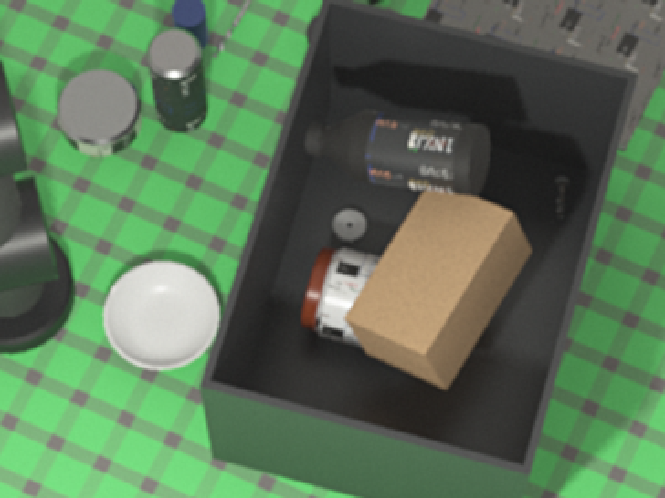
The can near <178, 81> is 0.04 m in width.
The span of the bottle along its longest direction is 0.14 m.
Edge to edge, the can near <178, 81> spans 0.04 m.
